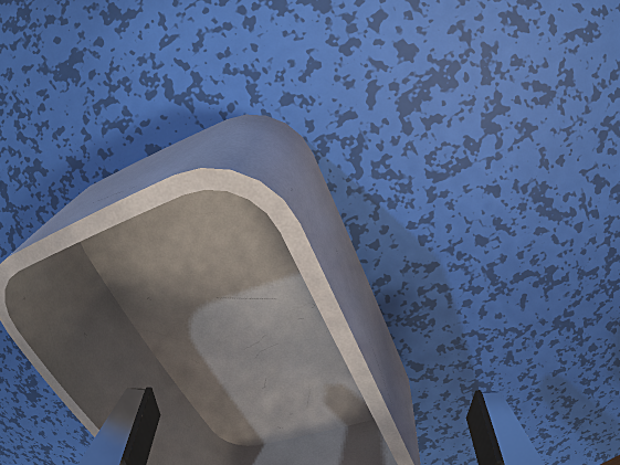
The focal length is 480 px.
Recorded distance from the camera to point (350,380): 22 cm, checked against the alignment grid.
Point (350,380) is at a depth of 22 cm.
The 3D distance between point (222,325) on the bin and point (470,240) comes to 11 cm.
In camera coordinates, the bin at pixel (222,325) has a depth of 21 cm.
